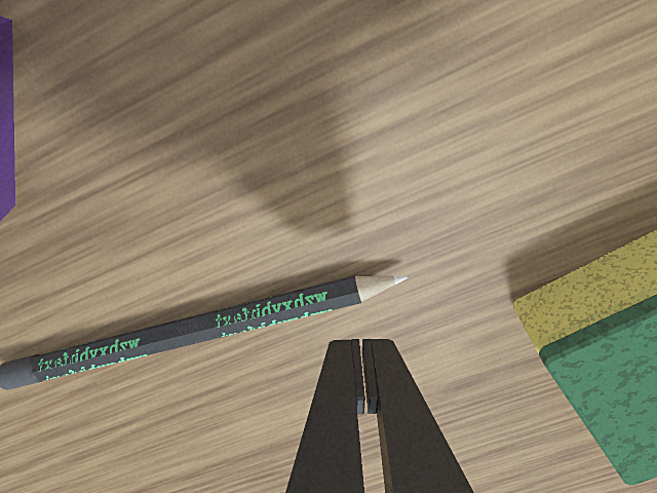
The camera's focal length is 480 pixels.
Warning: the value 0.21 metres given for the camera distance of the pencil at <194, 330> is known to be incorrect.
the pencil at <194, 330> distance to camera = 0.151 metres
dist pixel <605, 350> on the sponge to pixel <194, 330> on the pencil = 0.122 metres
